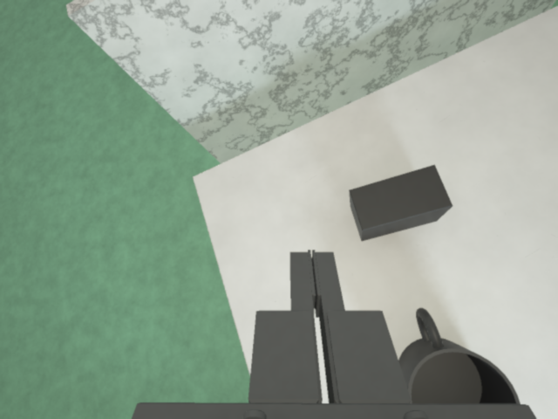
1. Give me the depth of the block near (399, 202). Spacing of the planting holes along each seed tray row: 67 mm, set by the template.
approx. 341 mm
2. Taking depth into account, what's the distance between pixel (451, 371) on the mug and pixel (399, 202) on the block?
approx. 202 mm
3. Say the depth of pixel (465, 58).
approx. 446 mm
